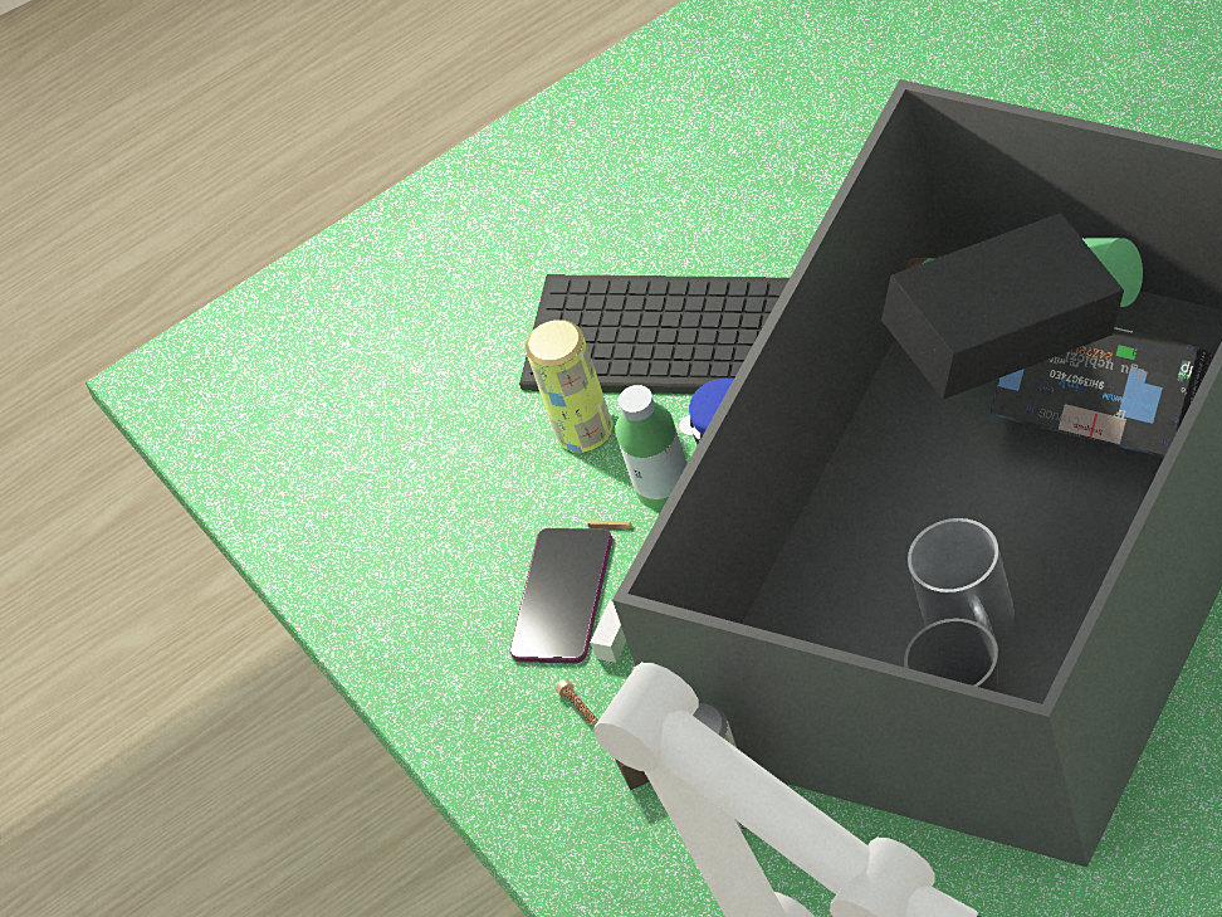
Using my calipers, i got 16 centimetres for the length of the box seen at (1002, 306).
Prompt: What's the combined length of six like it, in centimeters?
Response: 96 centimetres

